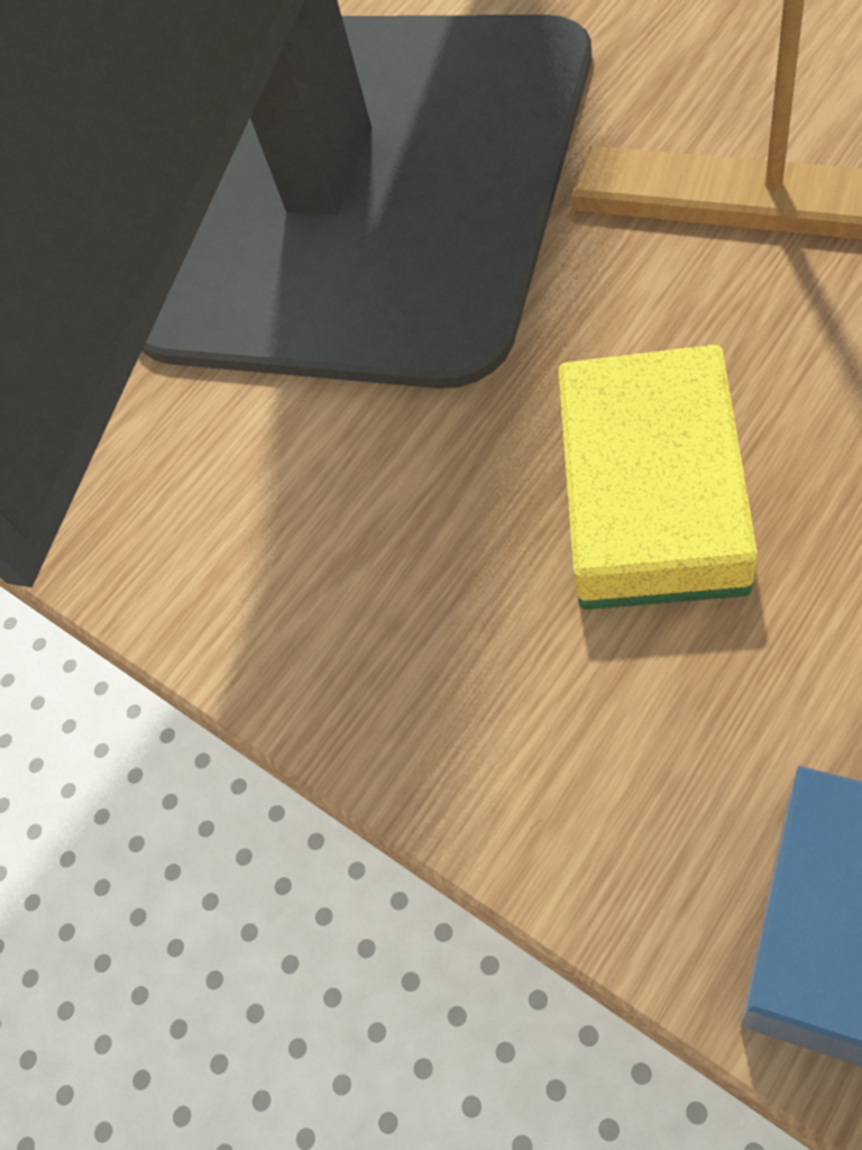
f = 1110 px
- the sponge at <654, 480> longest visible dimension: 9cm
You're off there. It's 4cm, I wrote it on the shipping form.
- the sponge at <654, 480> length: 4cm
